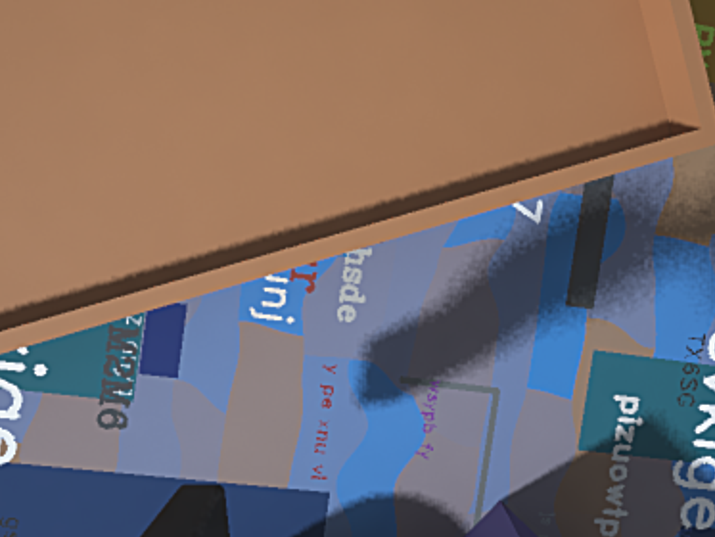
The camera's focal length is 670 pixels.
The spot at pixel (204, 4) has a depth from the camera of 134 mm.
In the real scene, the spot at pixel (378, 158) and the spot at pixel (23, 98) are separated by 67 mm, point to point.
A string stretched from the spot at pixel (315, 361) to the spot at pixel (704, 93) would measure 95 mm.
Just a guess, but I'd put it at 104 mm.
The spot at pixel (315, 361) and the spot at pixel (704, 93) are 95 mm apart.
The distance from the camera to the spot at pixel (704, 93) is 122 mm.
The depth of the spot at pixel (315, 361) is 141 mm.
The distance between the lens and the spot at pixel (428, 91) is 134 mm.
